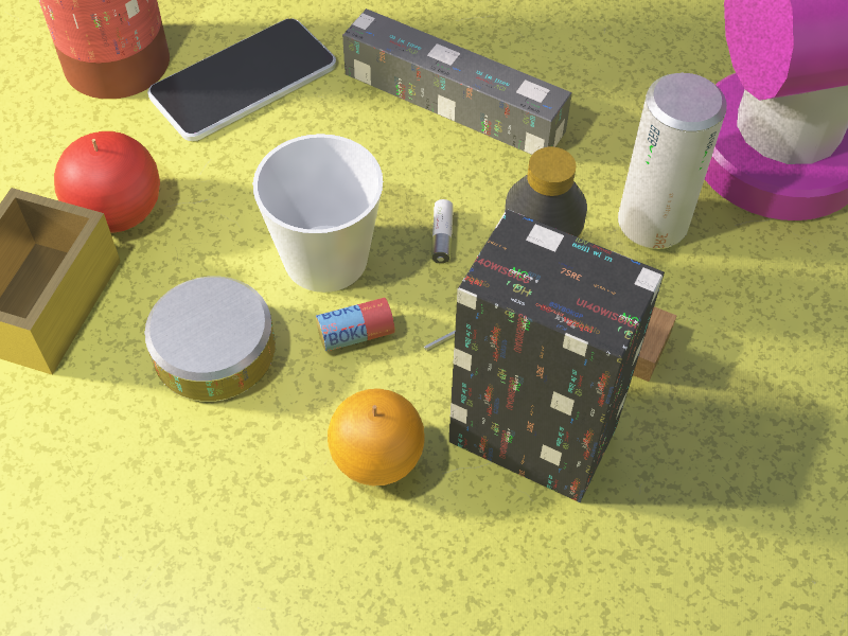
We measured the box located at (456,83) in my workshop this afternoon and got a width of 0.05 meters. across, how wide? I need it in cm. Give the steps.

Actual span = 5.0 cm, as given
So the width is 5.0 cm.
